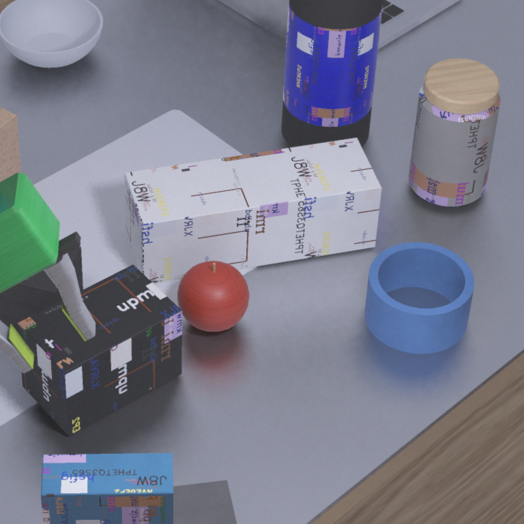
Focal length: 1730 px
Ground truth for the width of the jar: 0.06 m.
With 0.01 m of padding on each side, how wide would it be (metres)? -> 0.08 m
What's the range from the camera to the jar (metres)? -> 1.3 m
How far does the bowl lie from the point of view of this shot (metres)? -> 1.52 m
